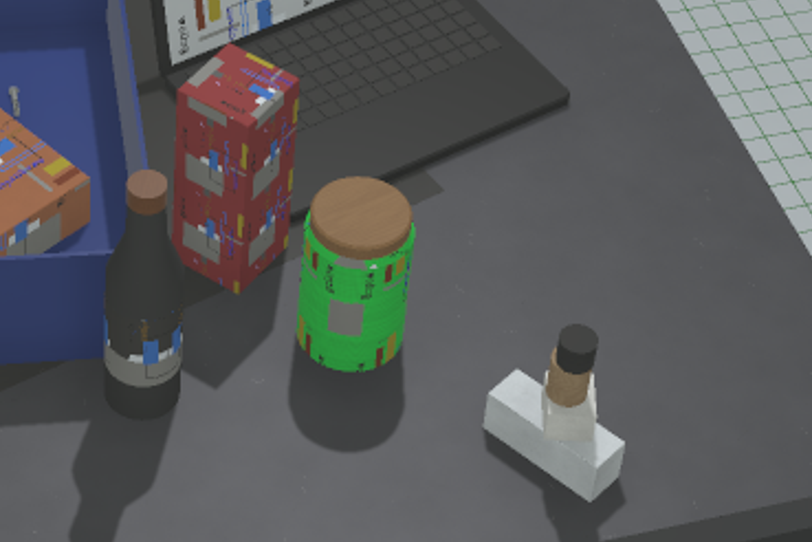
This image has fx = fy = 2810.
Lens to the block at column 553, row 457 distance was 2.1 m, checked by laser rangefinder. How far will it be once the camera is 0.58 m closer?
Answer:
Going by the figure you gave, it's 1.52 m.
